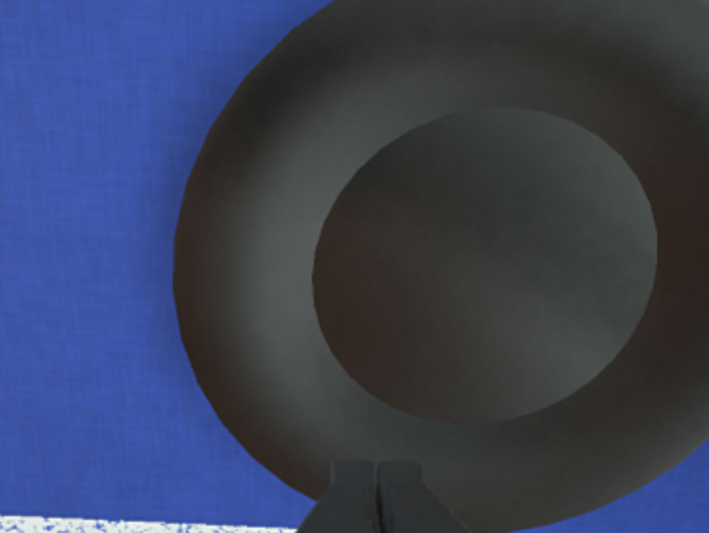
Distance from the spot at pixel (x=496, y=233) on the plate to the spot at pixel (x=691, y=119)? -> 7.8 centimeters
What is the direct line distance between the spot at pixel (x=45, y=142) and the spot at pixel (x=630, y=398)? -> 25.9 centimeters
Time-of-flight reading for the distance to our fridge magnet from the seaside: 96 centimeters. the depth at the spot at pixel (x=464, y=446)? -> 27.2 centimeters
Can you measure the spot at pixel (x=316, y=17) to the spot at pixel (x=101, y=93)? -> 8.4 centimeters
